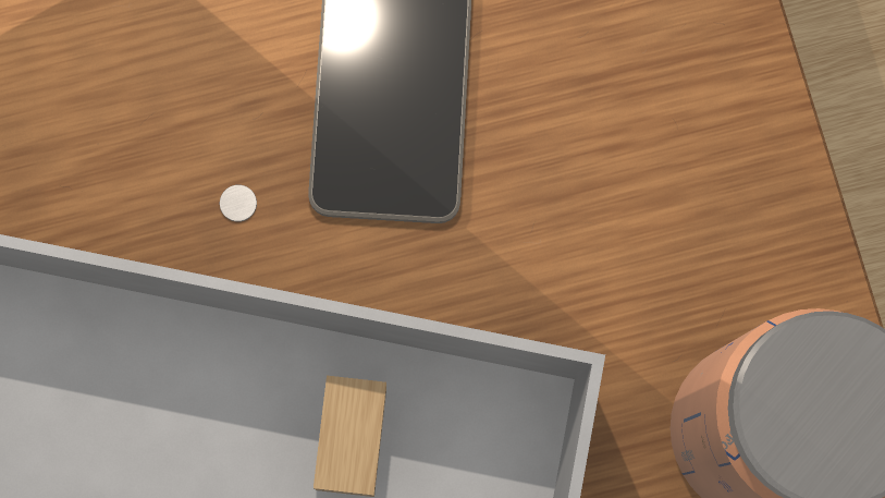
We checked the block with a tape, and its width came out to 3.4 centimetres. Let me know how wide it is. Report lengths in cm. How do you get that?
True span = 3.4 cm (as stated)
So the width is 3.4 cm.
